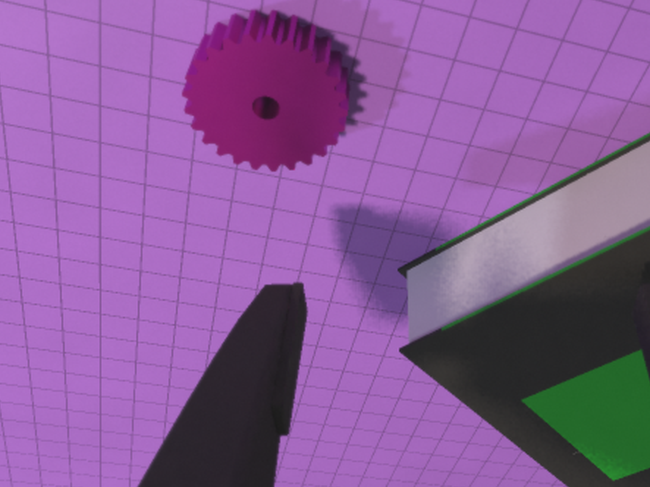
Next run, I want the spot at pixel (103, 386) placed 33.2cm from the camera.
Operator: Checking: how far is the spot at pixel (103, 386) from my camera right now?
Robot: 24.2cm.
